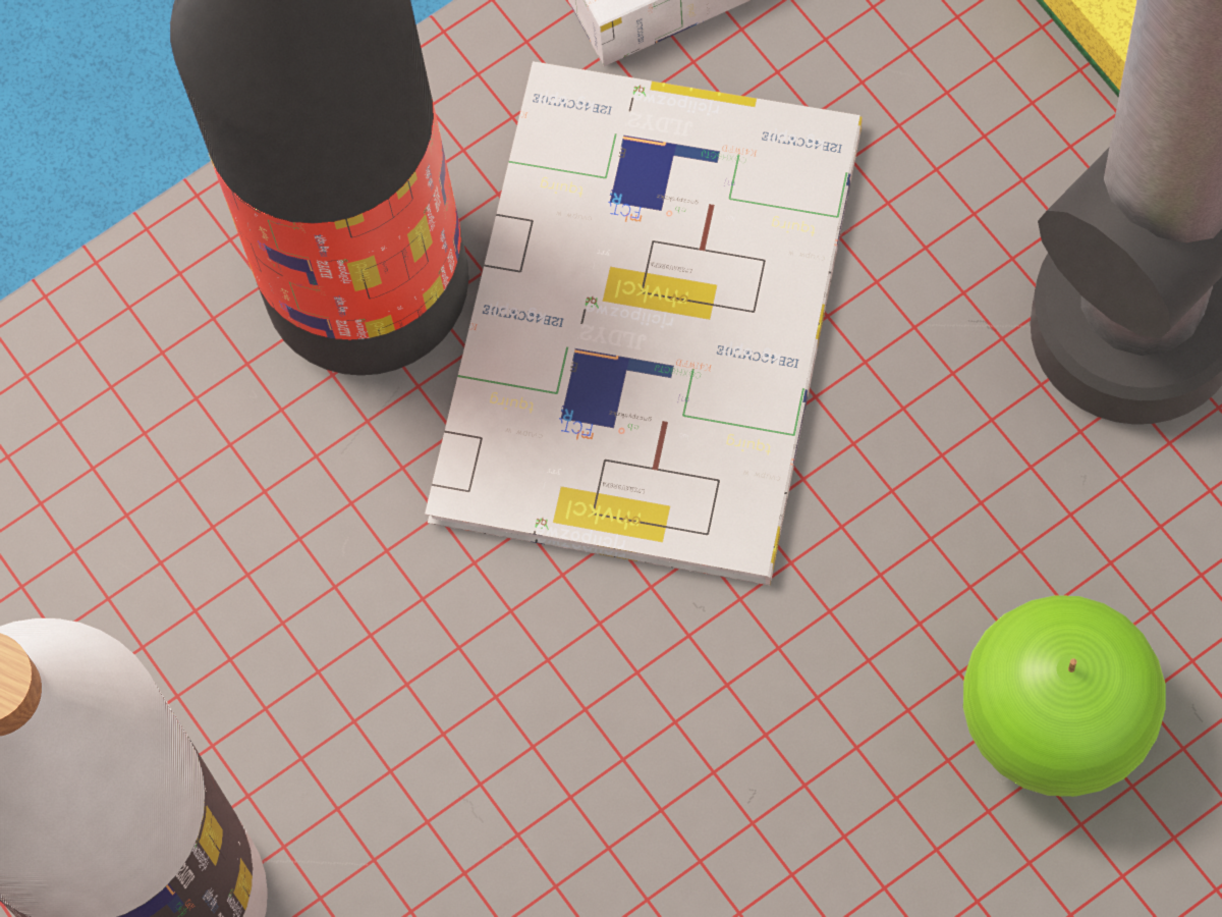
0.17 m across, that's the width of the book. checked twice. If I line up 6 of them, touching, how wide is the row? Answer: 1.02 m
